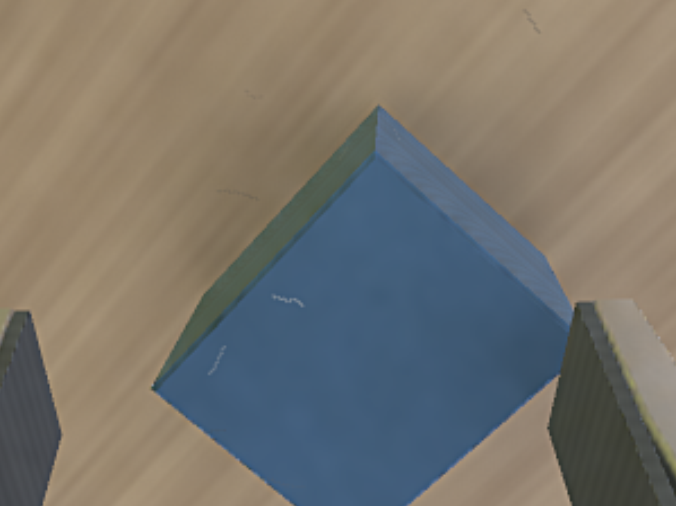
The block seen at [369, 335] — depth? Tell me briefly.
Maybe 115 mm.
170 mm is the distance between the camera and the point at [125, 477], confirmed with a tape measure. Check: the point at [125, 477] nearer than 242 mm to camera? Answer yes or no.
Yes
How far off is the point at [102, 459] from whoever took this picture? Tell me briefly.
169 mm.
